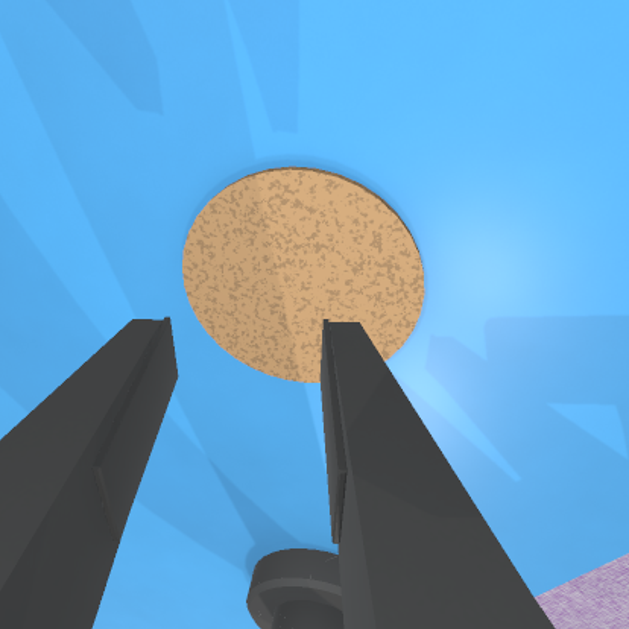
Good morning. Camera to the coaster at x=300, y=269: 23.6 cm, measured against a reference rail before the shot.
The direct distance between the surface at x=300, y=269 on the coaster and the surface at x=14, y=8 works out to 18 cm.
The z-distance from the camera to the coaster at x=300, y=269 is 23.6 cm.
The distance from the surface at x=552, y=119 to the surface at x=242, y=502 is 33.8 cm.
